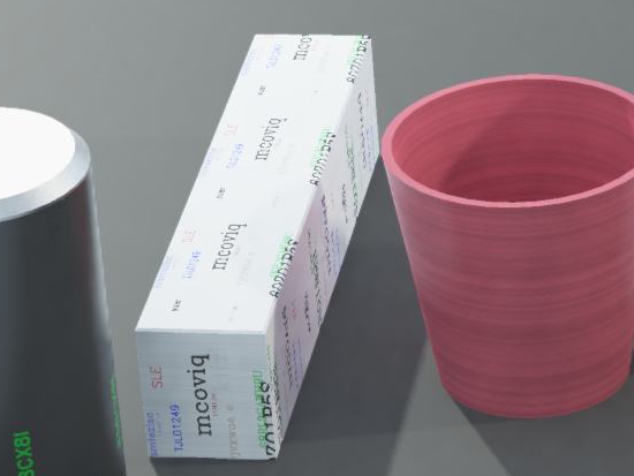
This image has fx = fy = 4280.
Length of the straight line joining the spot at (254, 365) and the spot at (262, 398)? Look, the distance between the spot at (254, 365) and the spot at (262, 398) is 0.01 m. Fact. 0.01 m
